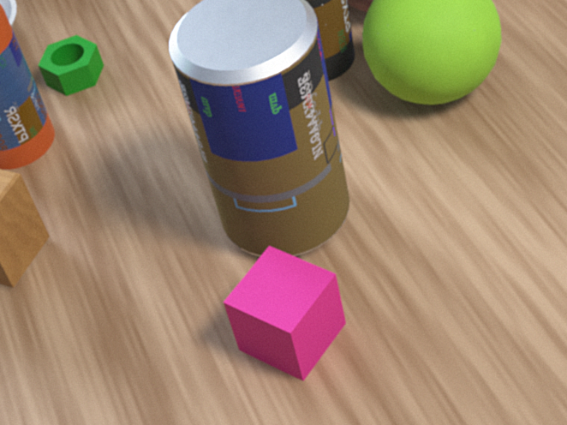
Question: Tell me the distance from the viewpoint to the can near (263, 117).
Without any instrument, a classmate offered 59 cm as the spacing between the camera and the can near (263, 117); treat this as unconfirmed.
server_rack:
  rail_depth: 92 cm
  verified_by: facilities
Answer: 49.6 cm

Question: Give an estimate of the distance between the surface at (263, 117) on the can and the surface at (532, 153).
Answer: 16.4 cm

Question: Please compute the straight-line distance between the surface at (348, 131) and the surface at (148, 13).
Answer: 17.8 cm

